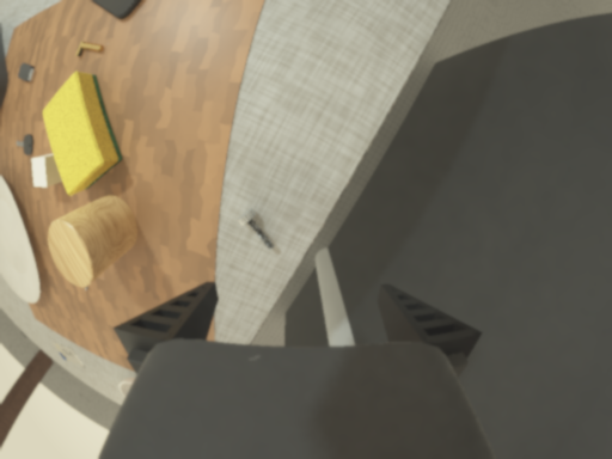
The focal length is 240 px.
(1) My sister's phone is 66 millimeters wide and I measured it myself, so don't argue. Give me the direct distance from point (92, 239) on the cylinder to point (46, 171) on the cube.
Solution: approximately 112 millimeters
